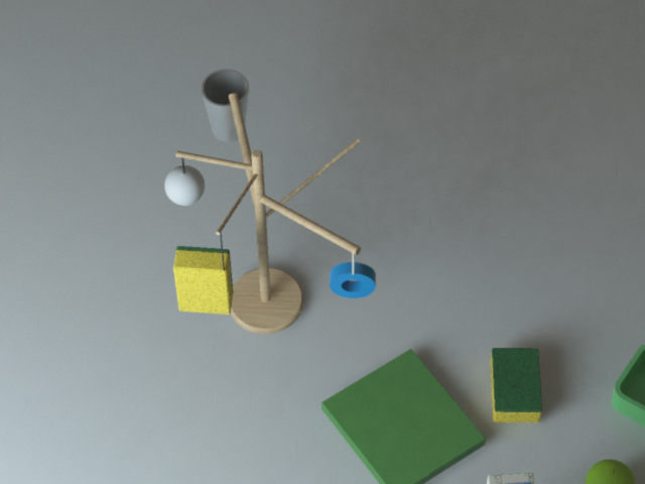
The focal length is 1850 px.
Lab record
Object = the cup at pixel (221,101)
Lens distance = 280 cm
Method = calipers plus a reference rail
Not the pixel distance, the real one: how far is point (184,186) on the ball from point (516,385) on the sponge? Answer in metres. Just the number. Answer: 0.58
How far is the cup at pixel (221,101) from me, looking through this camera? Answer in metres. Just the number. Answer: 2.8
